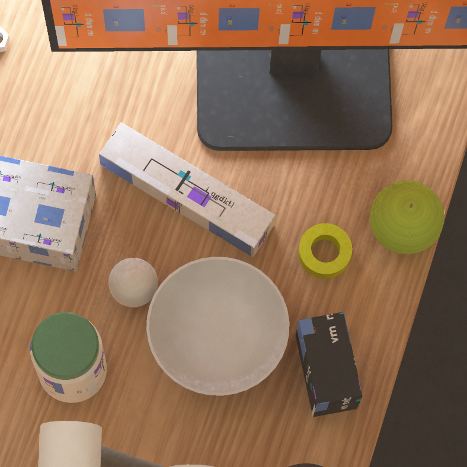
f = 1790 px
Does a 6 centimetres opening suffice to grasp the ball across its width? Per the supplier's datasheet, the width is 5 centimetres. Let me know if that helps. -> Yes
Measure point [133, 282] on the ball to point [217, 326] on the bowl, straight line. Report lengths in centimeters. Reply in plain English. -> I get 10 centimetres.
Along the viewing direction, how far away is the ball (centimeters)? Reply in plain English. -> 183 centimetres from the camera.
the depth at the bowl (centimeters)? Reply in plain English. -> Depth: 186 centimetres.
